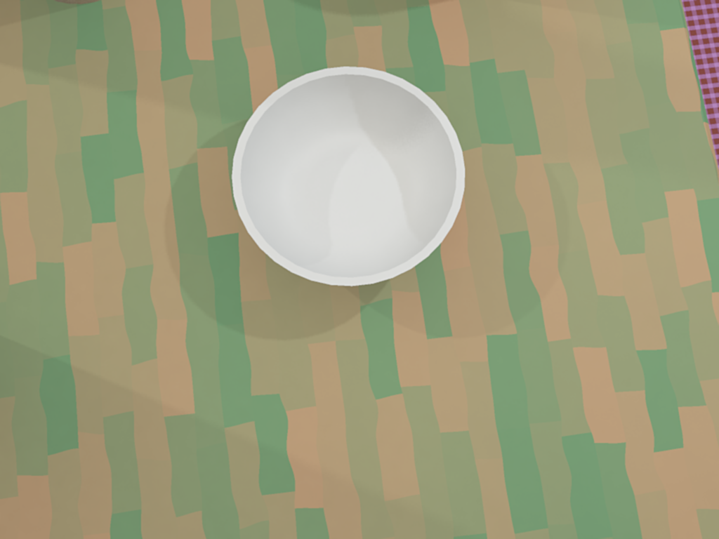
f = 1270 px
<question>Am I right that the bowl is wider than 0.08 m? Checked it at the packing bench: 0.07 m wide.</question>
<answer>No</answer>
